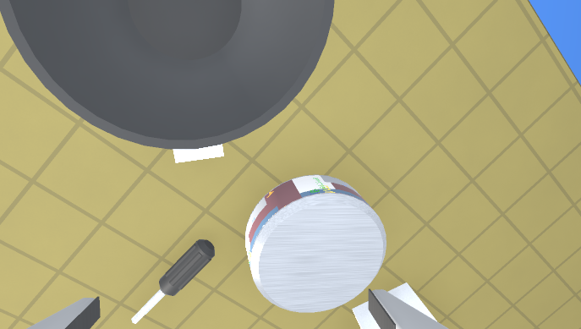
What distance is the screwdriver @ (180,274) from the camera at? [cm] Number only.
22.9
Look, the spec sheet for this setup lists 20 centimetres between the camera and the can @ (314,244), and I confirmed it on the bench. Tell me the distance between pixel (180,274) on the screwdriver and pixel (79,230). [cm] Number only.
6
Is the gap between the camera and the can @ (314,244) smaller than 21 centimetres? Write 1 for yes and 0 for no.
1
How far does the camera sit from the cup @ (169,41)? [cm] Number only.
17.3
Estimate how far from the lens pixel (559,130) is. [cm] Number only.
25
